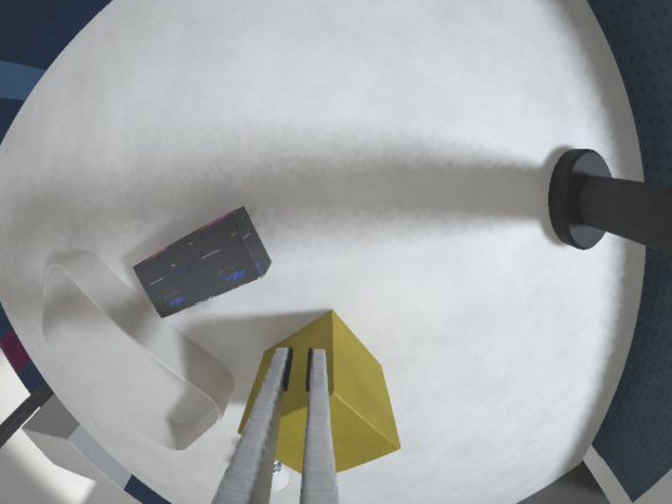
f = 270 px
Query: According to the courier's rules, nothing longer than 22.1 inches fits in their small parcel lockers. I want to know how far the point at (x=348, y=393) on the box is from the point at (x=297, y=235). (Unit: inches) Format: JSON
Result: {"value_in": 4.2}
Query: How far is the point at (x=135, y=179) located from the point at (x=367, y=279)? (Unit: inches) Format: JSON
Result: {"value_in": 7.7}
